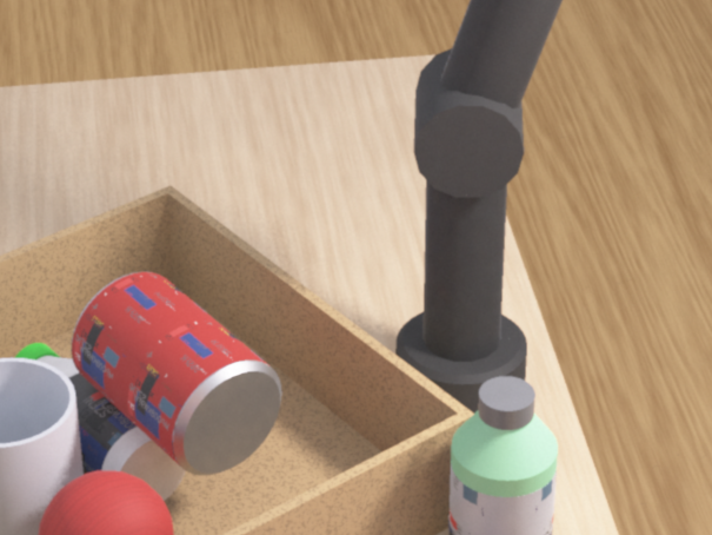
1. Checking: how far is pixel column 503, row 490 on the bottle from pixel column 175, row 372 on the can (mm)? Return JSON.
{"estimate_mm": 188}
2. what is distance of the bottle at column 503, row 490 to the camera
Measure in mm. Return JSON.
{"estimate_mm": 1180}
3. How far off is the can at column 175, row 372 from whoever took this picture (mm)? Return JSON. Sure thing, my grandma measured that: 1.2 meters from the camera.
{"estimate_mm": 1200}
